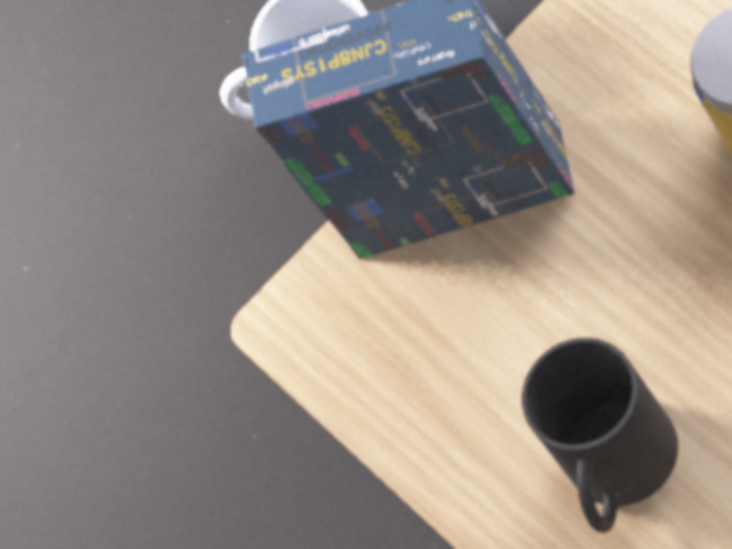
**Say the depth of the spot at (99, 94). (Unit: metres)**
3.5 meters

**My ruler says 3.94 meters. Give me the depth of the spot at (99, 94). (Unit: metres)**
3.94 meters

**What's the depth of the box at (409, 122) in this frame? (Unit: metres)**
3.62 meters

